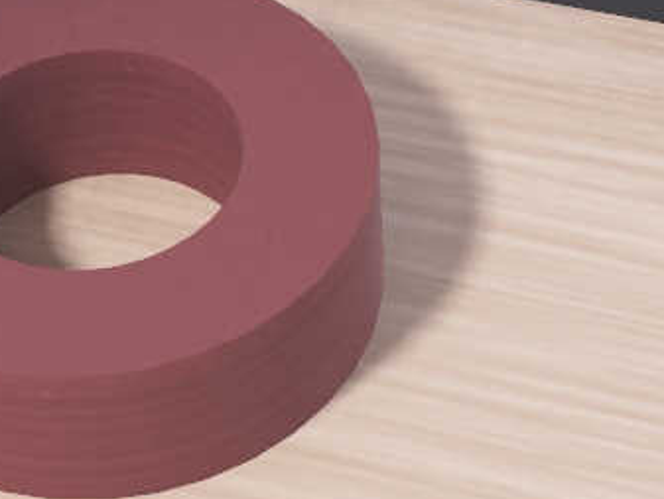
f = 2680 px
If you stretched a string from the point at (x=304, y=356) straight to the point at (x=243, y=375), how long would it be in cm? I get 0.8 cm.
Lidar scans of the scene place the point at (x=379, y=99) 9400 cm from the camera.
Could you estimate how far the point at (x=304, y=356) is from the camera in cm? Maybe 26.8 cm.
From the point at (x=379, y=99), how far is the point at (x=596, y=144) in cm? They're about 2.6 cm apart.
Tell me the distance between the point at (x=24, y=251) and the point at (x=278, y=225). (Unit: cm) Around 3.8 cm.
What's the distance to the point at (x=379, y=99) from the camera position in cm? Roughly 30.7 cm. The 9400 cm figure must have the wrong number or unit.
